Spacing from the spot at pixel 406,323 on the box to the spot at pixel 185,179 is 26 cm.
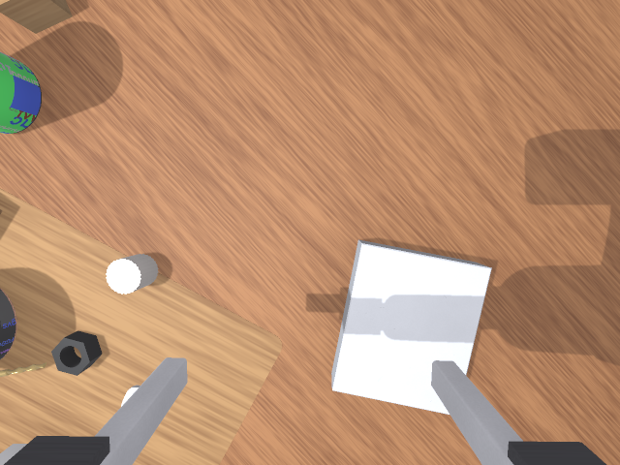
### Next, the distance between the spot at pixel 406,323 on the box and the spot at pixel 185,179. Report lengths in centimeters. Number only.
26

